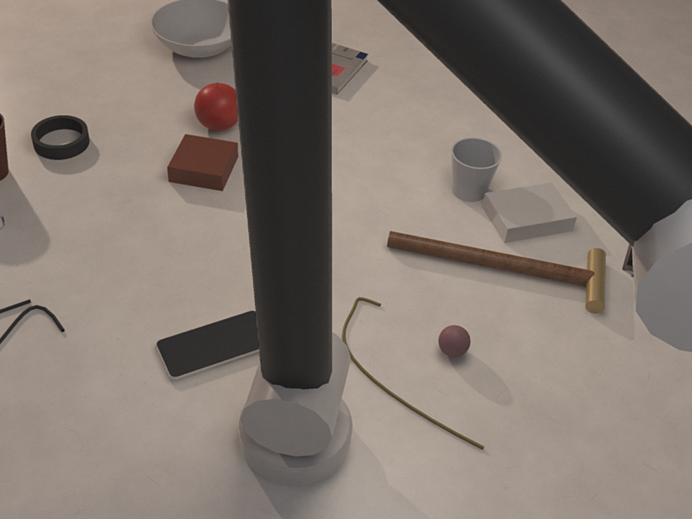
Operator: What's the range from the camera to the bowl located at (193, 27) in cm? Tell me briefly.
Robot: Roughly 174.2 centimeters from the viewpoint.
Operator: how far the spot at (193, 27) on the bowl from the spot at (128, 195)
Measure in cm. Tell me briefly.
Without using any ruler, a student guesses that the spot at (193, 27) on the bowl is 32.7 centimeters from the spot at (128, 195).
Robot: Close to 50.4 centimeters.
